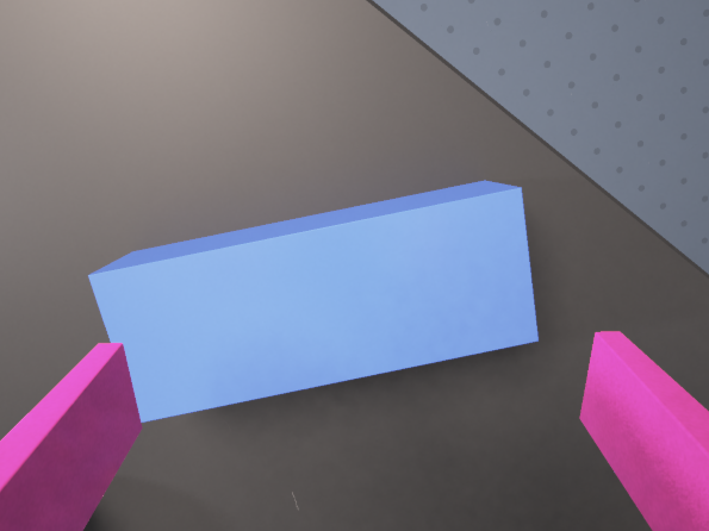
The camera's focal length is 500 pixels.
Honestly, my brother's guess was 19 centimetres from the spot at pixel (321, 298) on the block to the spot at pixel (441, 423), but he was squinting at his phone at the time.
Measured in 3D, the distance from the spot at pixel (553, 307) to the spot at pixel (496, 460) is 8 centimetres.
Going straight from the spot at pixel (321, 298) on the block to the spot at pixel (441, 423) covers 10 centimetres.
